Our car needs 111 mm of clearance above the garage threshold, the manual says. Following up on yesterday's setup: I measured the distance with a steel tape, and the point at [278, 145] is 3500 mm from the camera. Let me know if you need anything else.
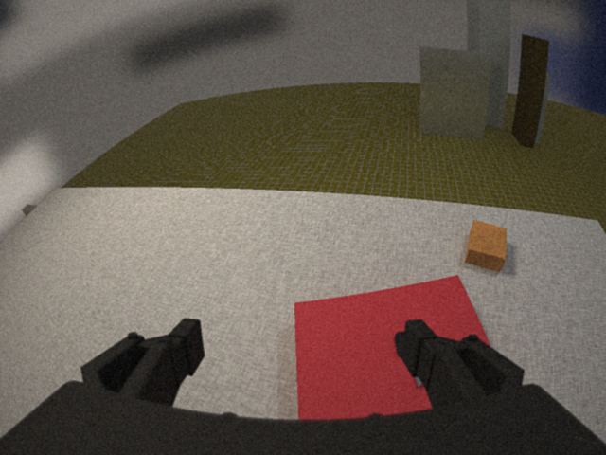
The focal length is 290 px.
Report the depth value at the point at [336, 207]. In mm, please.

641

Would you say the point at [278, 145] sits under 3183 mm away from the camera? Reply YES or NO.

NO

